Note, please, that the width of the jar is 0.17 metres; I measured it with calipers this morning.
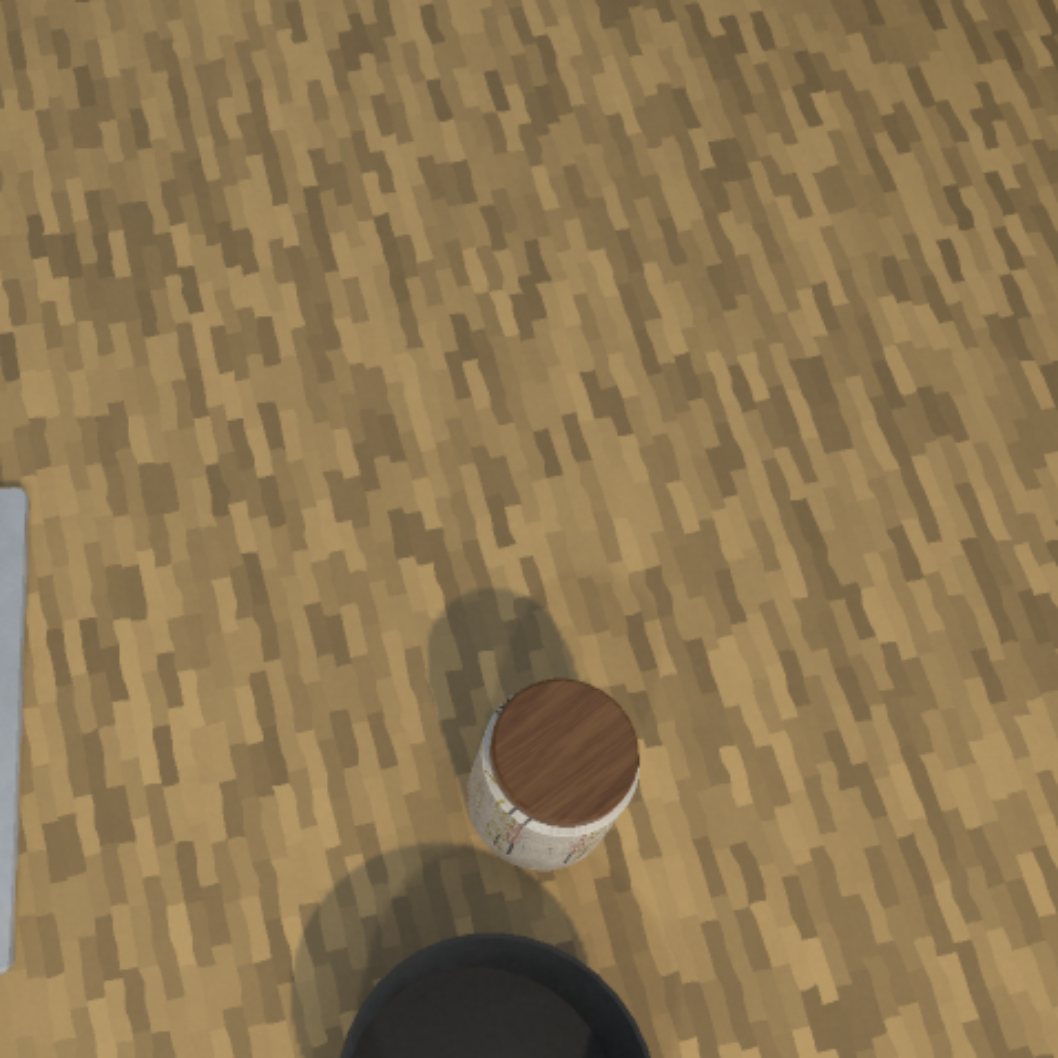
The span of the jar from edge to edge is 0.17 metres.
